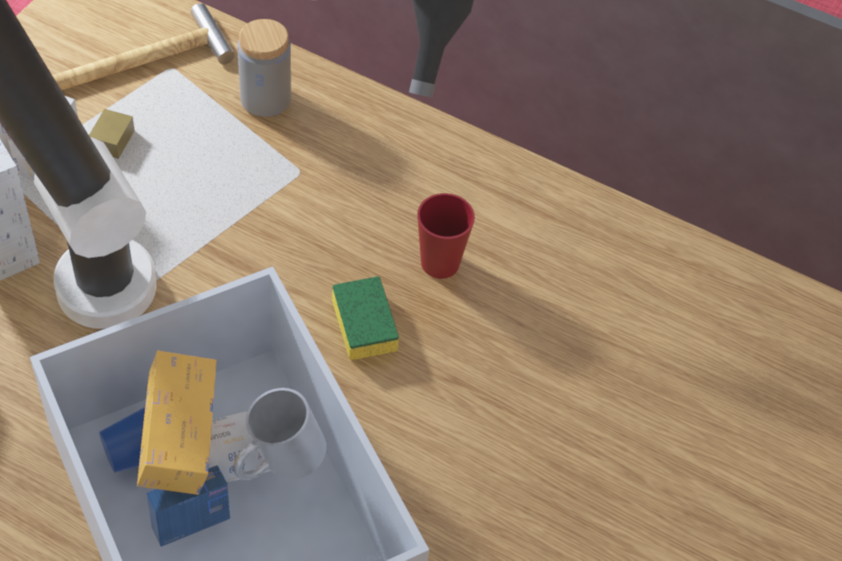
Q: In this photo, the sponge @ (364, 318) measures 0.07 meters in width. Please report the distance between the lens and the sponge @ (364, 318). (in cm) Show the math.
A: Real size = 7.0 cm (as stated)
Endpoints: (340, 325), (390, 310)
Size in the image = sqrt((390 - 340)^2 + (325 - 310)^2) = 52 px
Focal length ≈ 1460 px
Distance = focal length * real size / size in the image = 1460 * 7.0 / 52 = 196.5 cm
